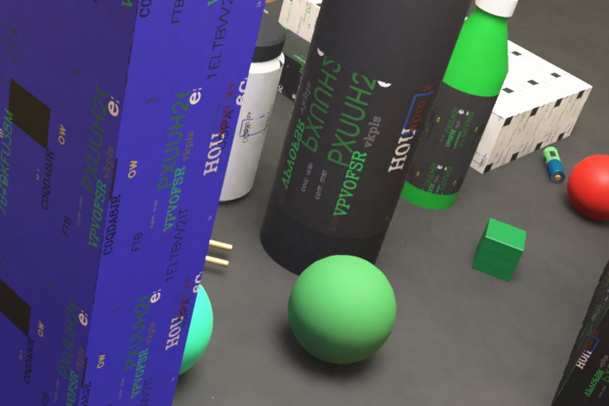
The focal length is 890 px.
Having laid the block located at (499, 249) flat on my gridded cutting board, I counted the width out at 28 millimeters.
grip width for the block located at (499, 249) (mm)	28
